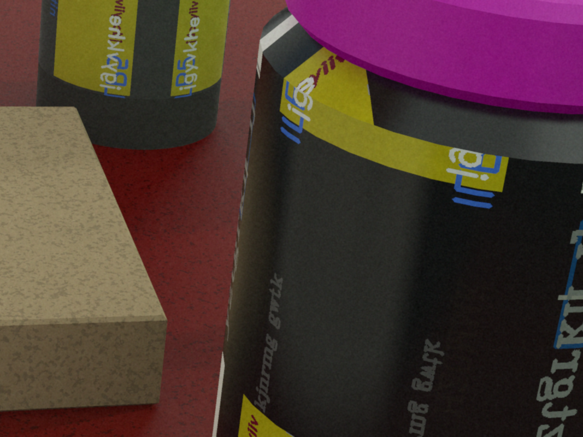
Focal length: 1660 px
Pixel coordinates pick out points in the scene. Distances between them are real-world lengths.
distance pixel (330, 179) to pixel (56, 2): 23.7 cm.
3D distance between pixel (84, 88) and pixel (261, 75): 21.6 cm.
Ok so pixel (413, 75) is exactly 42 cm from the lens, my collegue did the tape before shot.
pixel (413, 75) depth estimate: 42 cm.
